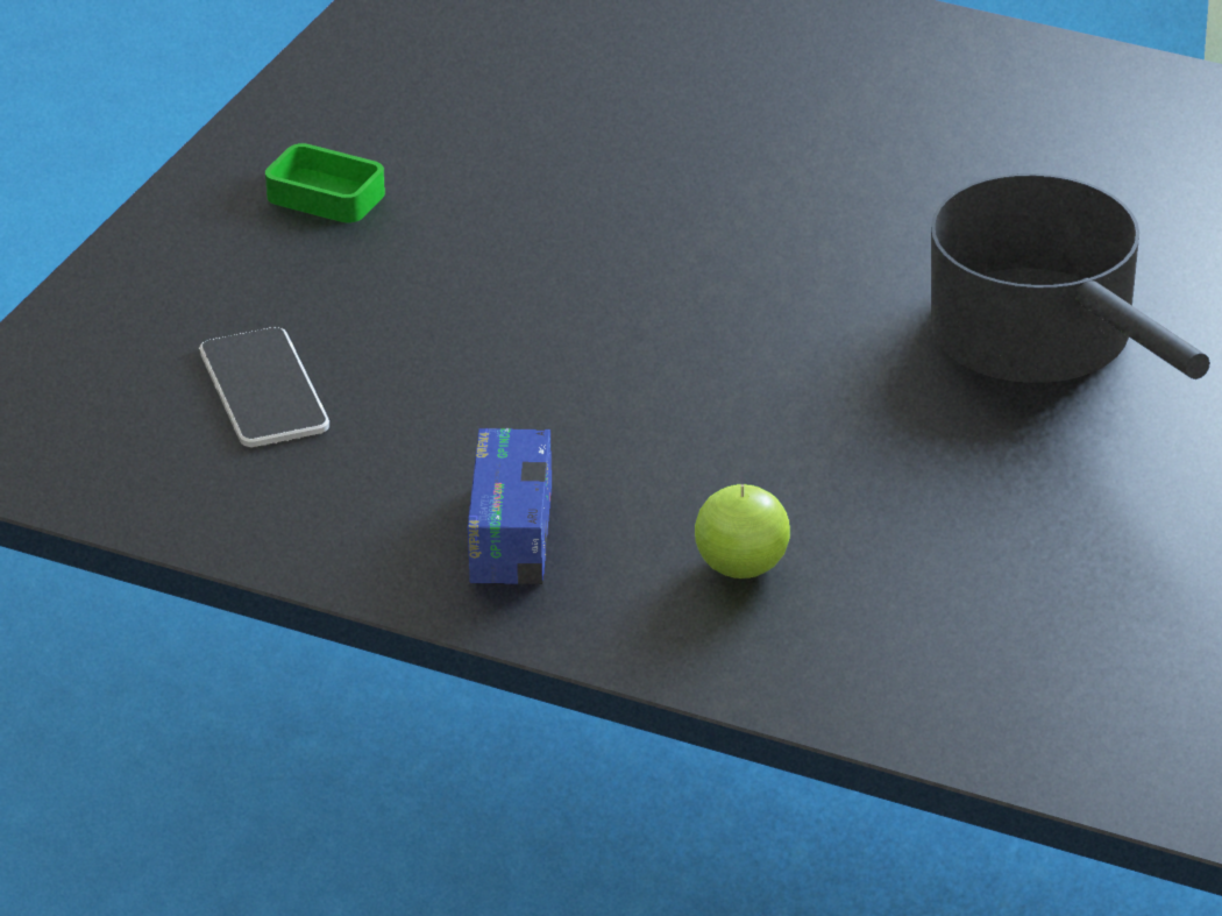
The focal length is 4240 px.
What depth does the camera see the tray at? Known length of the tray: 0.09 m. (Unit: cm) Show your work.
Real size: about 9.0 cm (given)
Endpoints: (267, 168), (381, 197)
Size in the image = sqrt((381 - 267)^2 + (197 - 168)^2) = 118 px
Depth = focal length * real size / size in the image = 4240 * 9.0 / 118 = 323.4 cm
